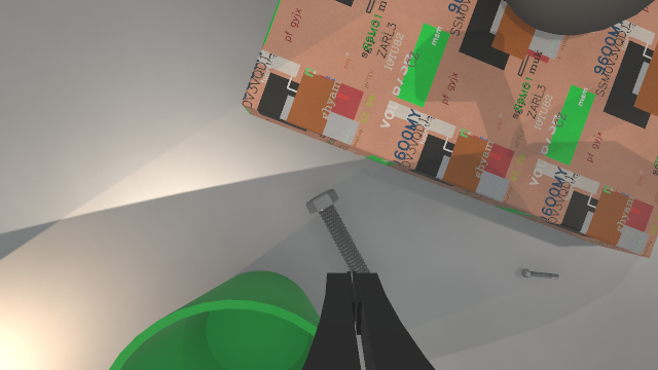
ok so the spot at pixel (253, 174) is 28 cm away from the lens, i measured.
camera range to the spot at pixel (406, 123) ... 24 cm.
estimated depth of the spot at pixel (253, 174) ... 28 cm.
